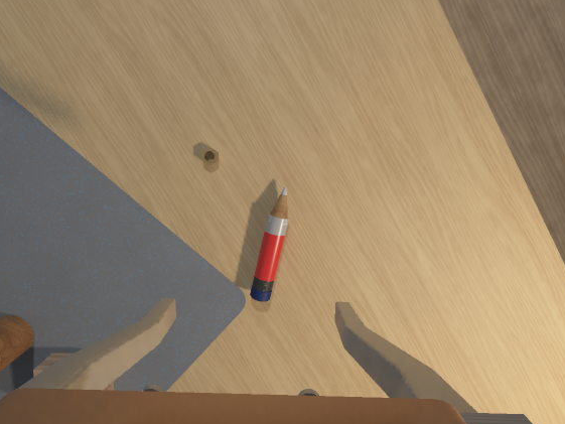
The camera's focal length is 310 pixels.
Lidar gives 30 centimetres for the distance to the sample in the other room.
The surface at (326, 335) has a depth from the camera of 29.1 centimetres.
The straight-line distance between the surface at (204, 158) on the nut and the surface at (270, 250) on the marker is 9.3 centimetres.
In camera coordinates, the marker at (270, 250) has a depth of 25.6 centimetres.
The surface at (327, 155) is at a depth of 26.4 centimetres.
